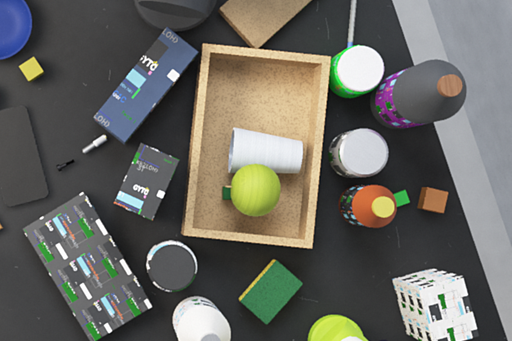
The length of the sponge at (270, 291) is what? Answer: approx. 0.09 m
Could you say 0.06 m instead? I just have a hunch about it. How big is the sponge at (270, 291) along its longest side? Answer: approx. 0.09 m
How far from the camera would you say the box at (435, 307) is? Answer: approx. 1.72 m
